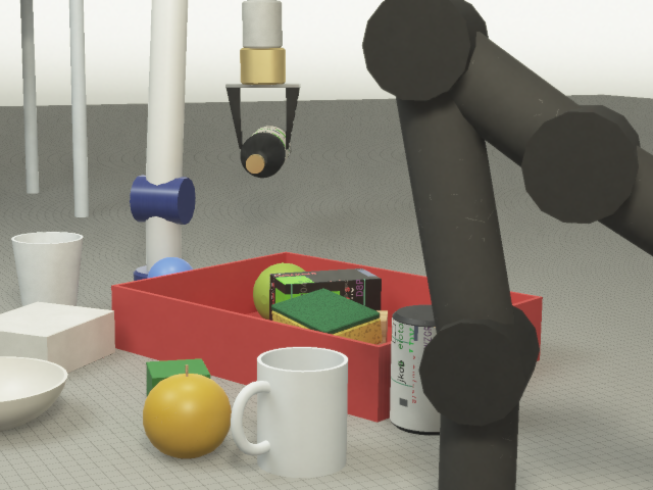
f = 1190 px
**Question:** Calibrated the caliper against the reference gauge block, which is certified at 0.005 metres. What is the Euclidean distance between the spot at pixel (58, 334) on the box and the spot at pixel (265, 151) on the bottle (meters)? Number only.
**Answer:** 0.782

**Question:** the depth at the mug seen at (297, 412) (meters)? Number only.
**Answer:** 0.991

